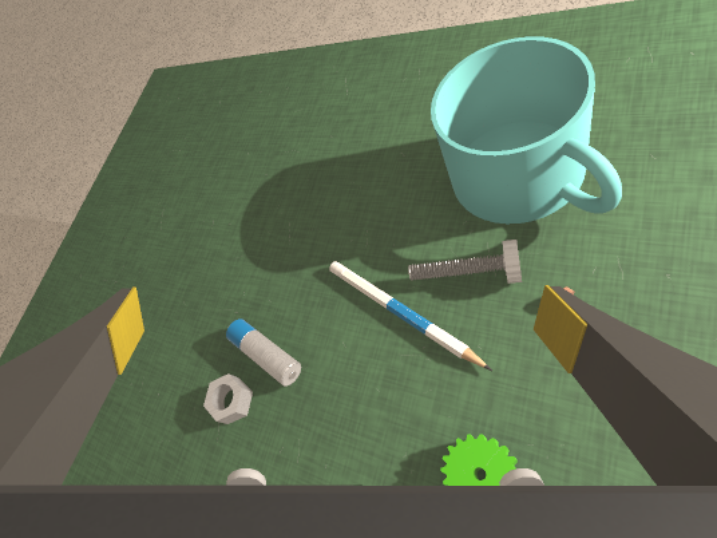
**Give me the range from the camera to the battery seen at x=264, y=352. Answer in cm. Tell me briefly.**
Maybe 35 cm.

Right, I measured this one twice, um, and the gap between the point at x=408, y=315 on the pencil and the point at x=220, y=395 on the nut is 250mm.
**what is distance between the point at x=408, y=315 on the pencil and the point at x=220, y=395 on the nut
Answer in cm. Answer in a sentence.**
The stated value is 25 cm.

